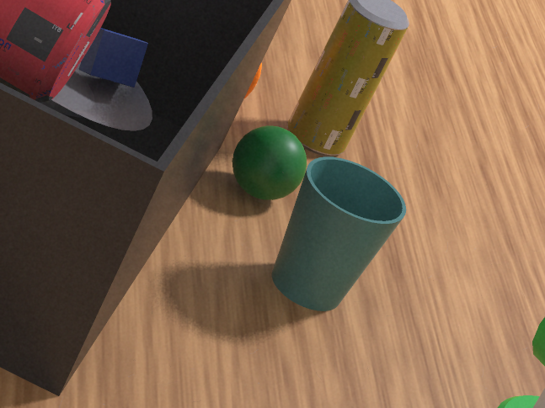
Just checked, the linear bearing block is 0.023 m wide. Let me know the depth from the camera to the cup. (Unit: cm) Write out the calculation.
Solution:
Real span ≈ 6.7 cm
Opposite edges: (289, 221), (378, 251)
Span in pixels = √((378 - 289)² + (251 - 221)²) = 94 px
Focal length ≈ 1840 px
Distance from the camera = focal length × real span / span in pixels = 1840 × 6.7 / 94 = 131.1 cm
